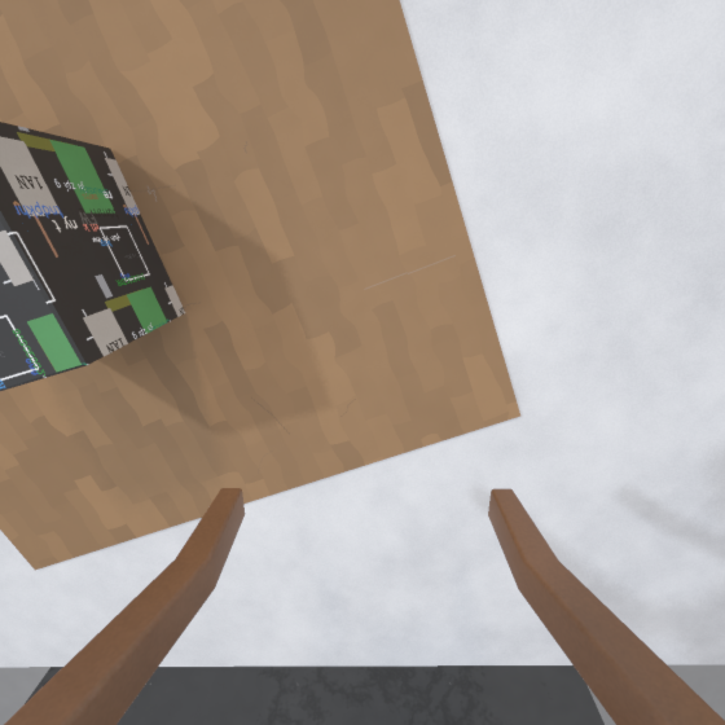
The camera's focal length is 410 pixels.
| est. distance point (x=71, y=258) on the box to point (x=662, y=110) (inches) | 8.3 |
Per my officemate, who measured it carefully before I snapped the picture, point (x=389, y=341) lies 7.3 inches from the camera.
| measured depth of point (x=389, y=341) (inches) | 7.3 |
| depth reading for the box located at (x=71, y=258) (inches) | 4.9 |
